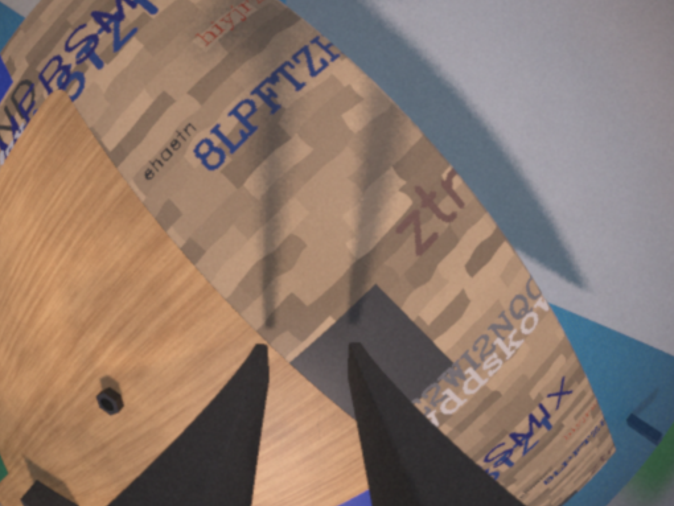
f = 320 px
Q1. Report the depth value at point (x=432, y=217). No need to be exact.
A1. I'd estimate 13 centimeters.

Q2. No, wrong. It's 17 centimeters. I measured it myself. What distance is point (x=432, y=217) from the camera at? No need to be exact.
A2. The stated value is 17 centimeters.

